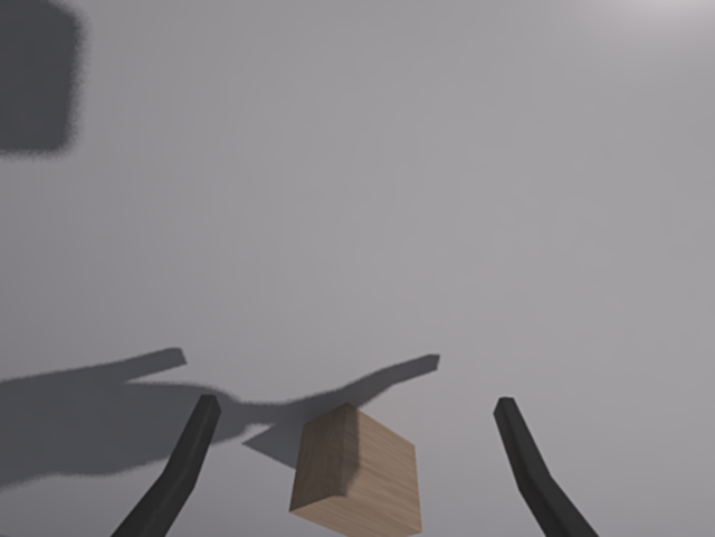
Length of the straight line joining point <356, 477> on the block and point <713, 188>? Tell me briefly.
approx 0.156 meters
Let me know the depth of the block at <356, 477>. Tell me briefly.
0.149 meters or so.
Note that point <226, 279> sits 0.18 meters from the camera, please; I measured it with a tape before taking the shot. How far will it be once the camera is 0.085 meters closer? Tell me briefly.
It works out to 0.095 meters.
